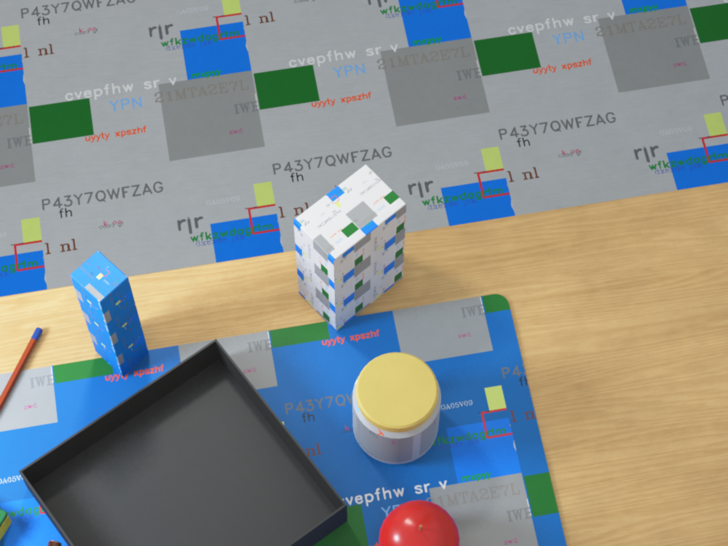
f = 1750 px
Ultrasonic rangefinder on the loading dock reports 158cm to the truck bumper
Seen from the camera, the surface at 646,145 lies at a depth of 288cm.
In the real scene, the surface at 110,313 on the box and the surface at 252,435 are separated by 21cm, point to point.
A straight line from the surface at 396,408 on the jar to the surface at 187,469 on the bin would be 24cm long.
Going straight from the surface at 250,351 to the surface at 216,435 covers 10cm.
